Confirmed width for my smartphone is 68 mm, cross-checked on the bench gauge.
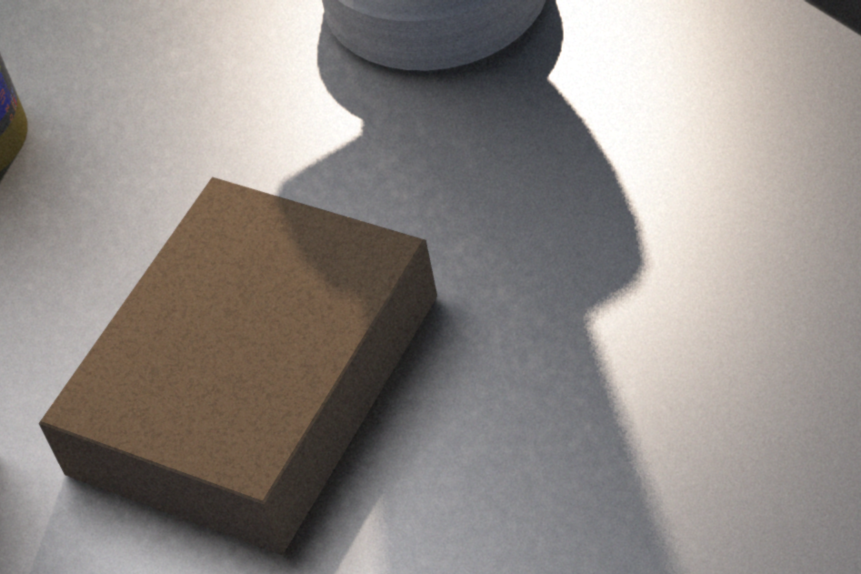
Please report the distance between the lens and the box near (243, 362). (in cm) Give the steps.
Actual size ~ 9.5 cm
Edge pixels: (133, 290), (359, 425)
Size in pixels = sqrt((359 - 133)**2 + (425 - 290)**2) = 263 px
Focal length ~ 1970 px
Distance from the camera = focal length * actual size / size in pixels = 1970 * 9.5 / 263 = 71.2 cm
